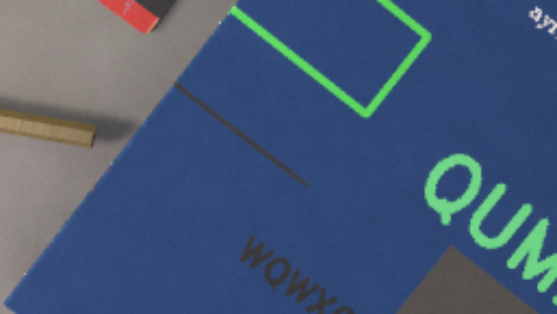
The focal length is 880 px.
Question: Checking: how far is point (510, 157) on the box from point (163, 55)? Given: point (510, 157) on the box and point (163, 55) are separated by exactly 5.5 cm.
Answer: 5.5 cm

